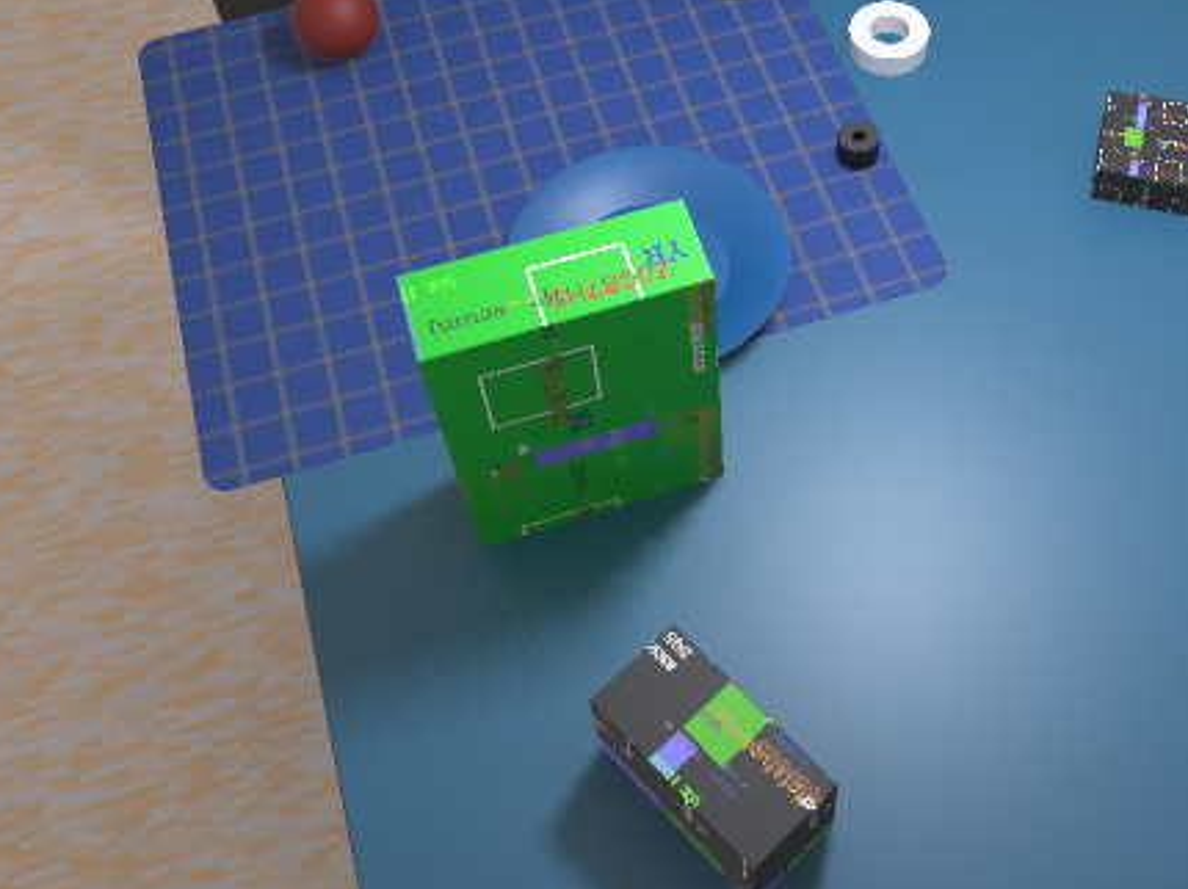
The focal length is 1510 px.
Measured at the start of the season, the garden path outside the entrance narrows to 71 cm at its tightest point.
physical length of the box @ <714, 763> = 14 cm
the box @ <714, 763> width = 8 cm
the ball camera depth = 115 cm
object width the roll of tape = 6 cm
